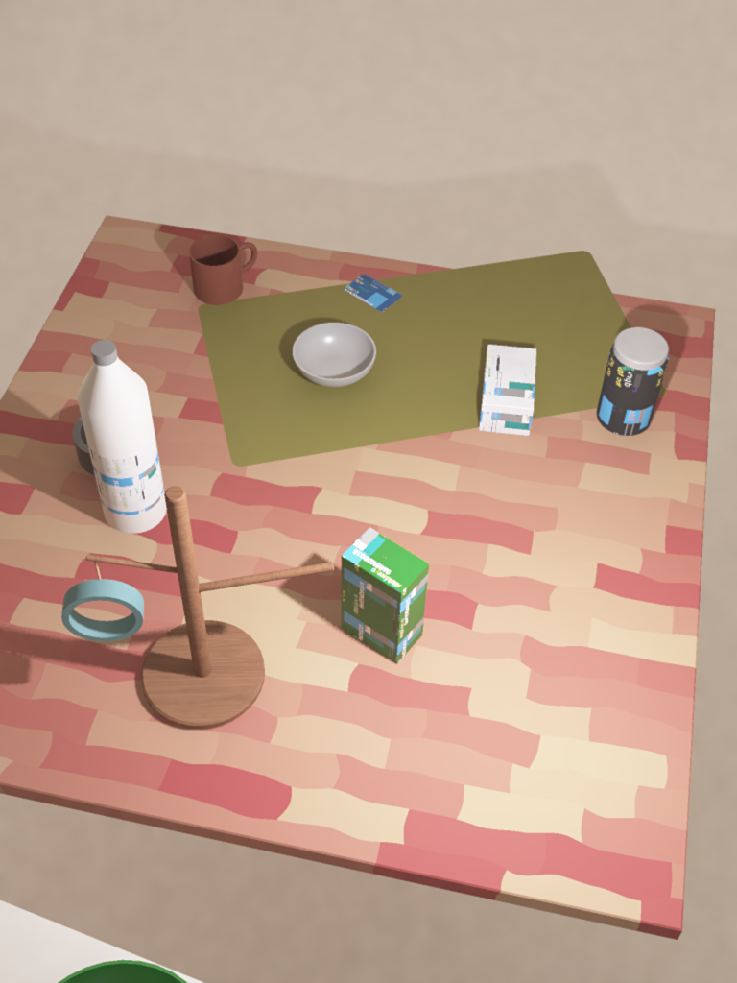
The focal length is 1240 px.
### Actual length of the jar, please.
0.17m

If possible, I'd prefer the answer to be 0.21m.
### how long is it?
0.17m

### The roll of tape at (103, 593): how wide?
0.09m

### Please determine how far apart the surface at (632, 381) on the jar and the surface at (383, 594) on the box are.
0.53m

